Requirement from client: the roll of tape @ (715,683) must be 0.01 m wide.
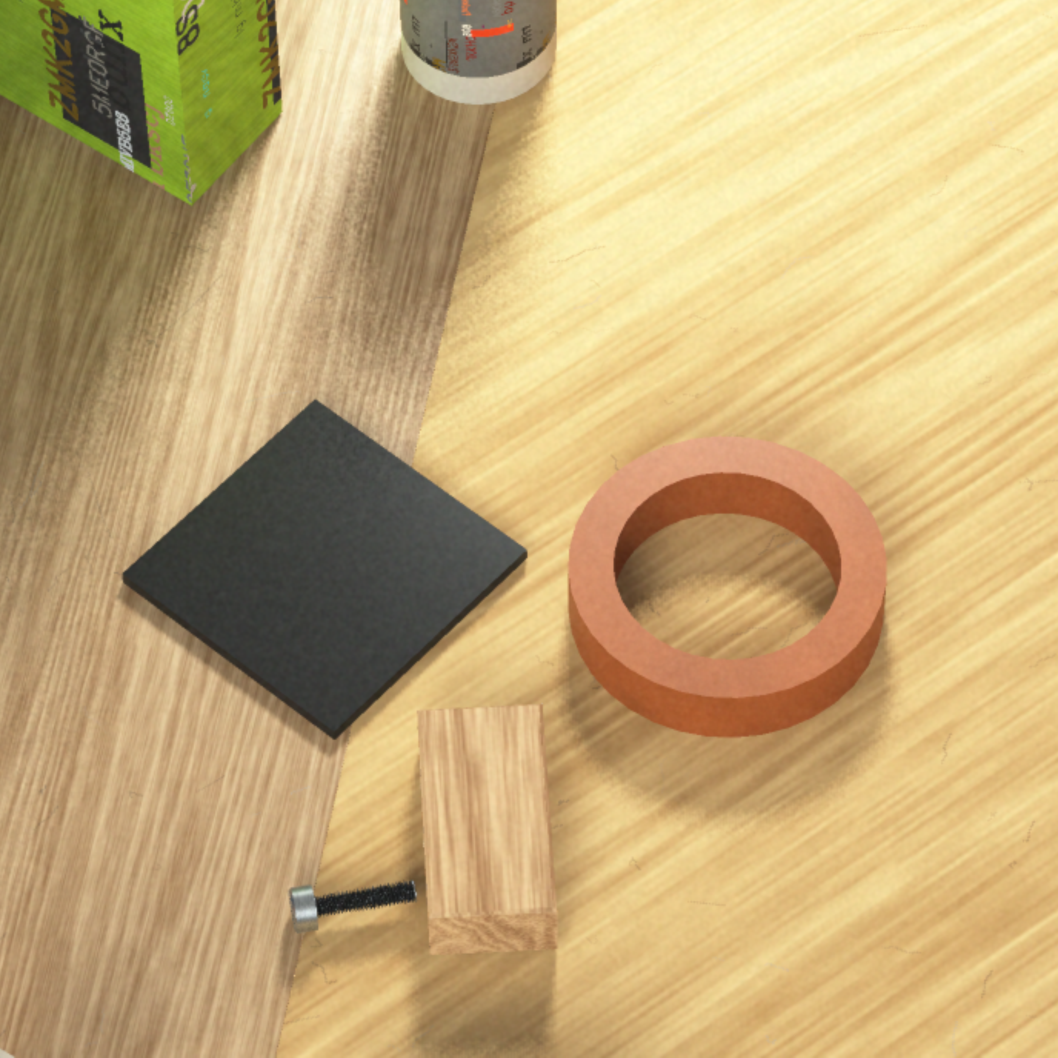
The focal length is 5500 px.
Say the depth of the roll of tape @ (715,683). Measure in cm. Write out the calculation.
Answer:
Actual size ~ 10.5 cm
Opposite edges: (568, 587), (884, 587)
Size in the image = 884 - 568 = 316 px
Depth = focal length * actual size / size in the image = 5500 * 10.5 / 316 = 182.8 cm
